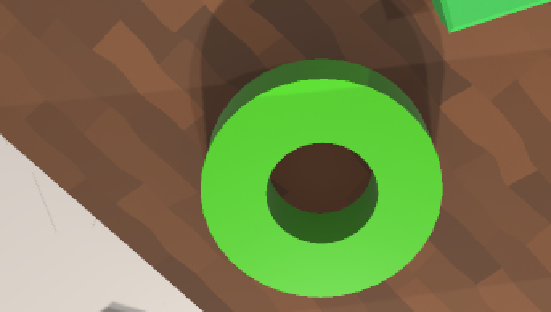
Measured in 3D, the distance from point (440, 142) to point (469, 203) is 0.9 inches.
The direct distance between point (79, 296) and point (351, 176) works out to 3.9 inches.
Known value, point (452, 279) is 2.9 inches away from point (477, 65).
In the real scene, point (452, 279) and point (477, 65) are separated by 2.9 inches, point to point.
